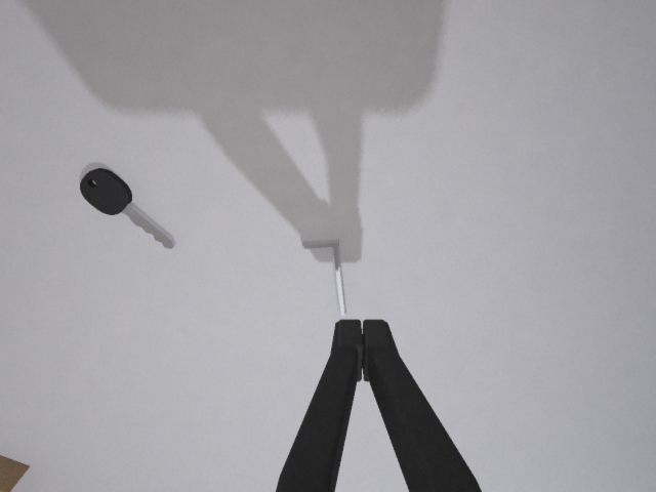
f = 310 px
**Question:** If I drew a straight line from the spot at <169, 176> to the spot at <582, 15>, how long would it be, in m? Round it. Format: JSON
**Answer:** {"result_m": 0.17}

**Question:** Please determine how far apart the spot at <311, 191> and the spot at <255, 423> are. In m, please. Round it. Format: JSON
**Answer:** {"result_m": 0.2}

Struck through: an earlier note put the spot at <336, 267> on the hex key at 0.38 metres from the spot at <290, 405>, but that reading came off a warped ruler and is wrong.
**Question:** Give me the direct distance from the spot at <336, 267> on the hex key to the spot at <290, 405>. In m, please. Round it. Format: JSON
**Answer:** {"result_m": 0.13}

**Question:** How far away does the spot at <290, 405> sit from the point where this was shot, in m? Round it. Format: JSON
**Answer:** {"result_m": 0.23}

